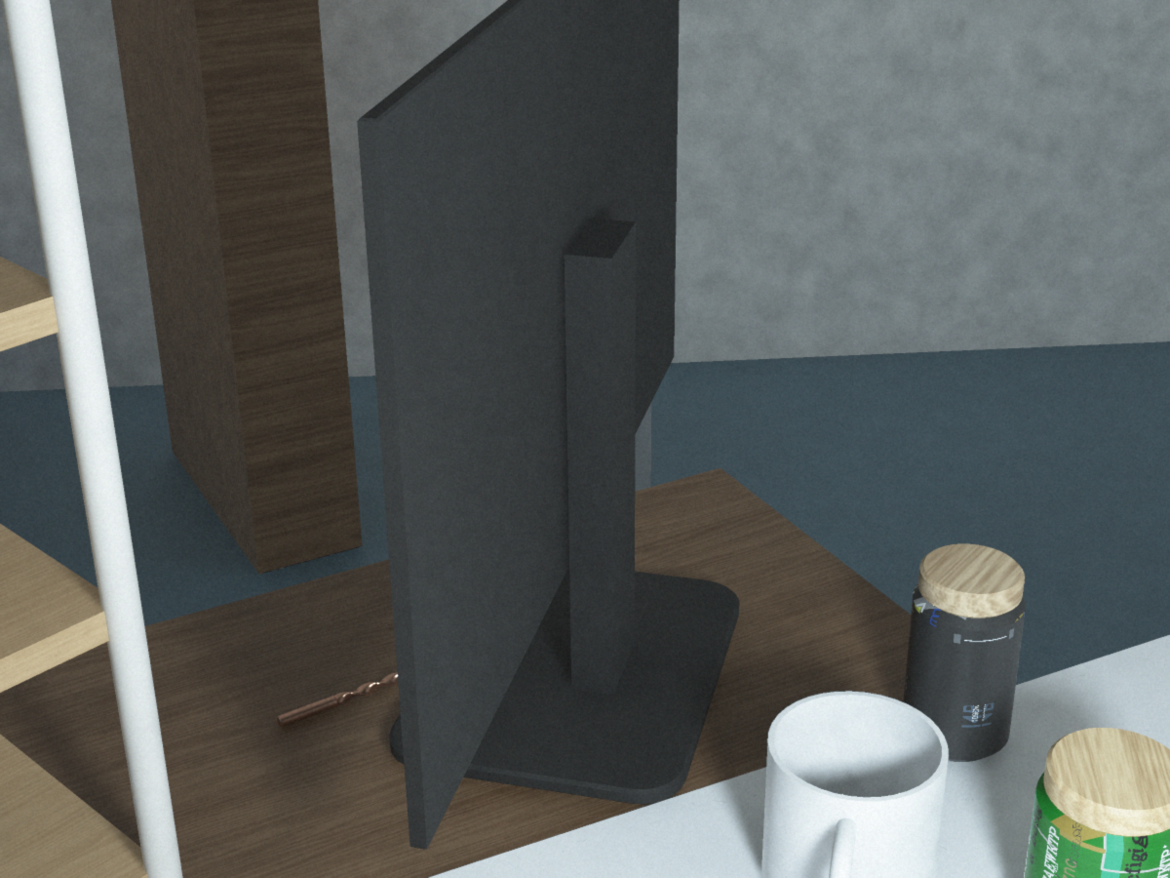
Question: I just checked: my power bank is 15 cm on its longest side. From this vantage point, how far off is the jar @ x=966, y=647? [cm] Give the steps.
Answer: Physical size ≈ 12.0 cm
Edges: (954, 761), (974, 544)
Size in the image = sqrt((974 - 954)^2 + (761 - 544)^2) = 218 px
Focal length ≈ 1730 px
Depth = focal length * physical size / size in the image = 1730 * 12.0 / 218 = 95.2 cm
